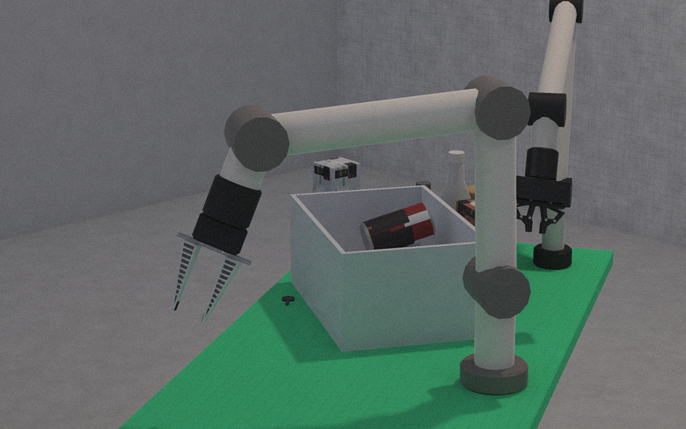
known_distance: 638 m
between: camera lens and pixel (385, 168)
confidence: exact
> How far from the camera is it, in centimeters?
About 638 centimeters, going by the photo. Is 638 m a typo?
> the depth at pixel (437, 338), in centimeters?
268 centimeters
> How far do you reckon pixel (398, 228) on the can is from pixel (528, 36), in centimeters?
304 centimeters
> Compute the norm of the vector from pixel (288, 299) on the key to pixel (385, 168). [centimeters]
352 centimeters
